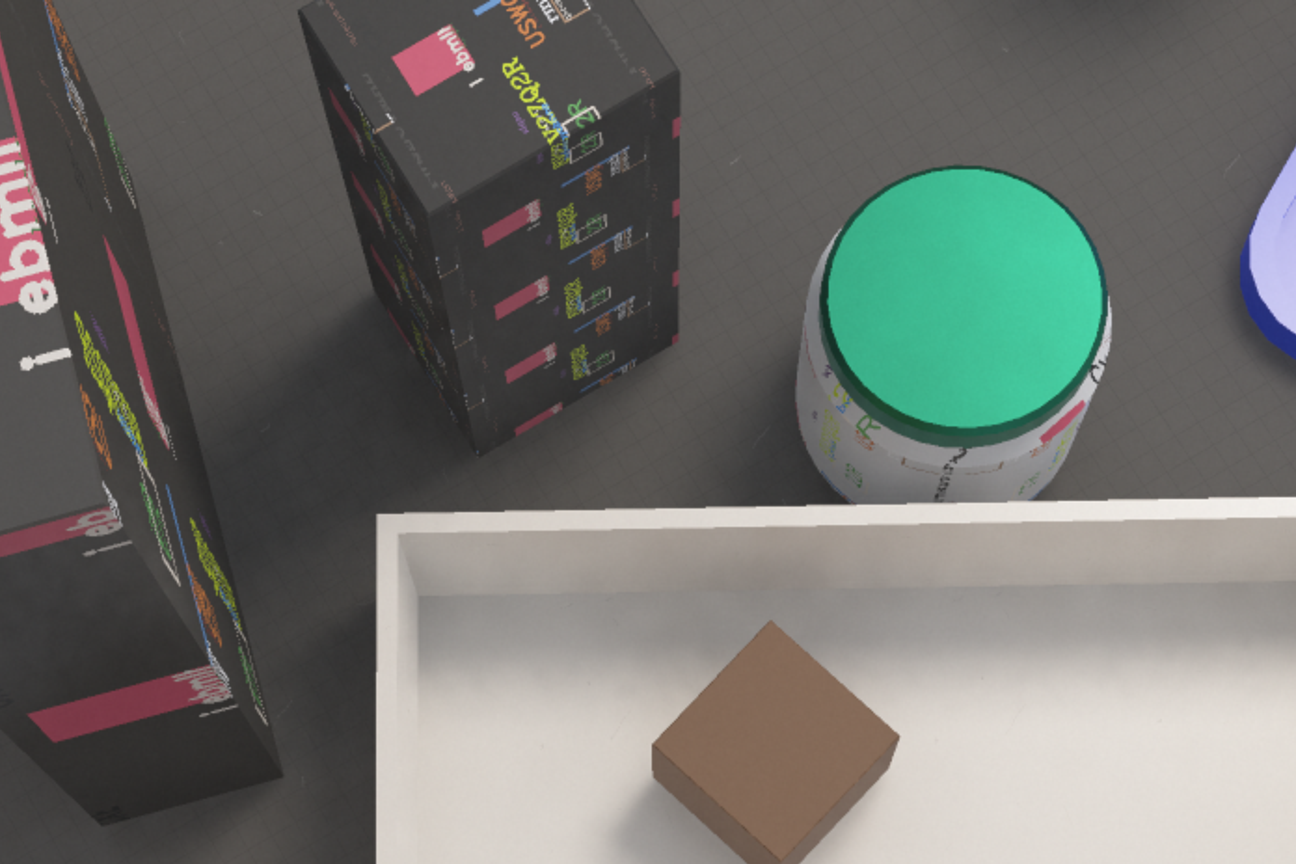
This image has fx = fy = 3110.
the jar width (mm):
85
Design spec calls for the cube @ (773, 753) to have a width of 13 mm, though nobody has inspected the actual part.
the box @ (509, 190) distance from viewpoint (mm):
765
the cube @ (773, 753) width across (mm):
52
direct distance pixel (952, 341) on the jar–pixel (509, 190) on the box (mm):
151
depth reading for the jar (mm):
851
